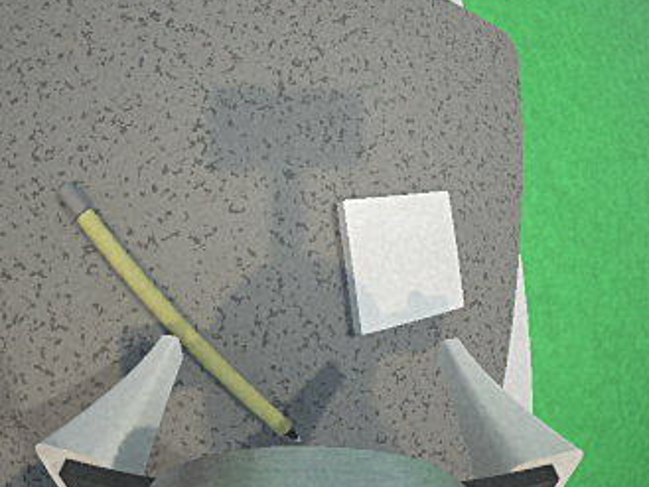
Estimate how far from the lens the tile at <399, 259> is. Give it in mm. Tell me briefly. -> Somewhere near 188 mm.
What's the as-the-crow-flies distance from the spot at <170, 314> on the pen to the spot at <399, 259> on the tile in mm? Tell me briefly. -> Roughly 101 mm.
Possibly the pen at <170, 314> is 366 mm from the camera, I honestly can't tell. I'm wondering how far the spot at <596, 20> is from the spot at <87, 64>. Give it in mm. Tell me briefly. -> 2200 mm or so.
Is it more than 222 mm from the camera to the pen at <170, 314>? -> No.
